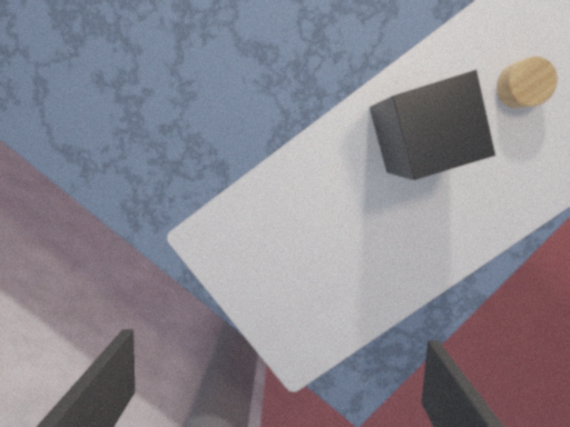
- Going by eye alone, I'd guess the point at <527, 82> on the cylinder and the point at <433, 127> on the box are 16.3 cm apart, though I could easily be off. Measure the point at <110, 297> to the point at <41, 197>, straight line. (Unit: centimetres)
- 28.6 cm
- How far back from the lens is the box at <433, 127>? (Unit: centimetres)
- 33.7 cm
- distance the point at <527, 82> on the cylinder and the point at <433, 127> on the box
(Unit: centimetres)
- 14.2 cm
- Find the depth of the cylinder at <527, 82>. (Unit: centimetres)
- 40 cm
